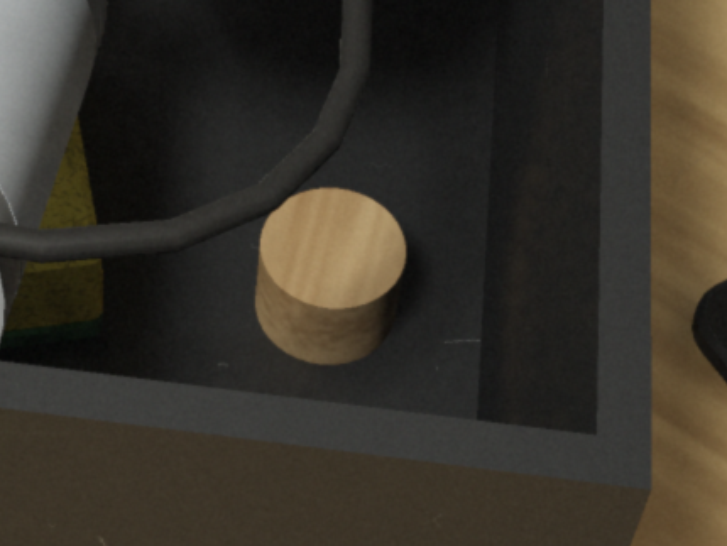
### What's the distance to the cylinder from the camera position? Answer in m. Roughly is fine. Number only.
0.49

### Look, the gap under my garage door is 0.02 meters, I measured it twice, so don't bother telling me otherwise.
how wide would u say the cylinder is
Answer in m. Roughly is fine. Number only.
0.03

